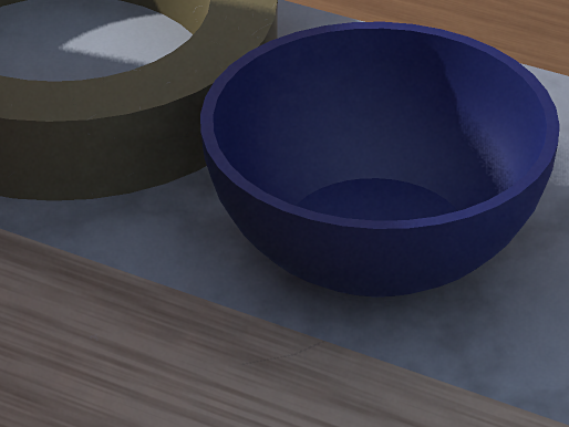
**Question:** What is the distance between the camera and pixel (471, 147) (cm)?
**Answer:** Somewhere near 72.6 centimeters.

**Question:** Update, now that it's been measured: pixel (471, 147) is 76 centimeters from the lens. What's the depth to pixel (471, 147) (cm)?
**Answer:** 76 centimeters, going by the figure you gave.

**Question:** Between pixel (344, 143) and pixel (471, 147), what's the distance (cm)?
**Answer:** Straight line: 3.3 centimeters.

